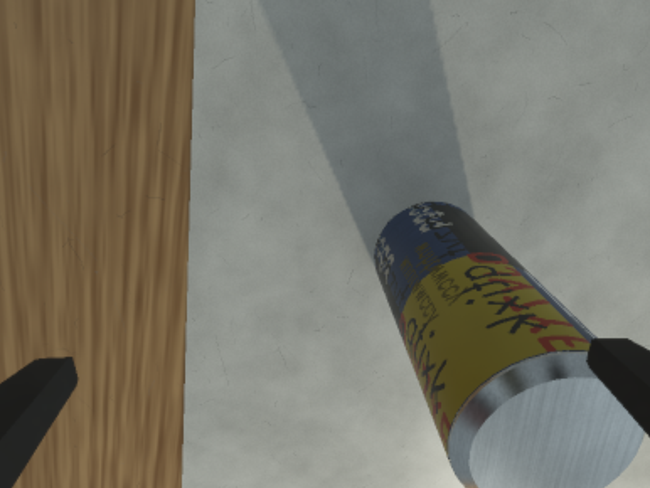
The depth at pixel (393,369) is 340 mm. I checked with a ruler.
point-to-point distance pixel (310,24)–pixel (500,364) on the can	192 mm
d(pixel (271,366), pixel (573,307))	207 mm
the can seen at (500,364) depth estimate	151 mm
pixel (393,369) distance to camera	340 mm
